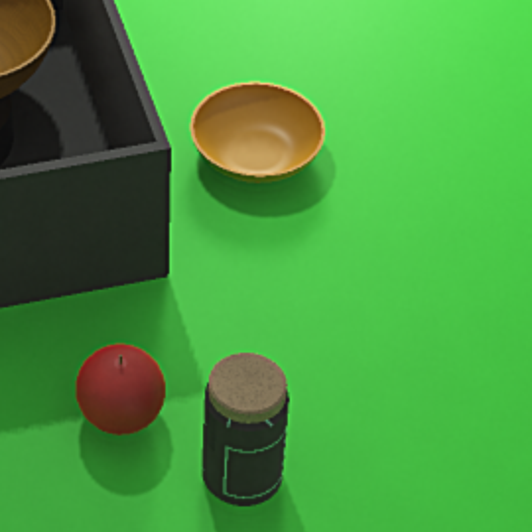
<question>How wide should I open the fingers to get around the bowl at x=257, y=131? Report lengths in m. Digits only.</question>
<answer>0.13</answer>
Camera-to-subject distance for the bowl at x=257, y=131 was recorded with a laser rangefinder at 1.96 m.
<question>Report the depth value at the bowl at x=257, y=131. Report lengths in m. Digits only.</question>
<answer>1.96</answer>
